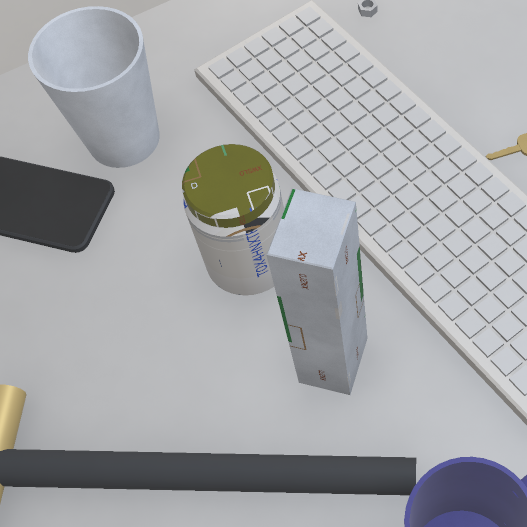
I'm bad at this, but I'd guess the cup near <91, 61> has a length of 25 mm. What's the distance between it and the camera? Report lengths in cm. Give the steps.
Physical span ≈ 12.6 cm
Endpoints: (61, 15), (155, 147)
Span in the image = √((155 - 61)² + (147 - 15)²) = 162 px
Focal length ≈ 940 px
Depth = focal length · physical span / span in the image = 940 · 12.6 / 162 = 73.1 cm
